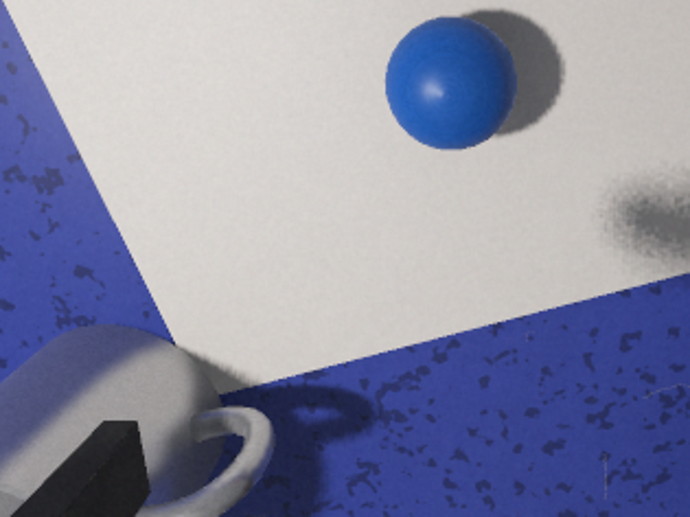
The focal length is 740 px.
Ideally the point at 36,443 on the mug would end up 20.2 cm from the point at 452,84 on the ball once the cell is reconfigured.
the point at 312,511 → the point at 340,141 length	16 cm.
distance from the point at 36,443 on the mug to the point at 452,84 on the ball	16.1 cm.
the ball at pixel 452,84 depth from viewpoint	20 cm.
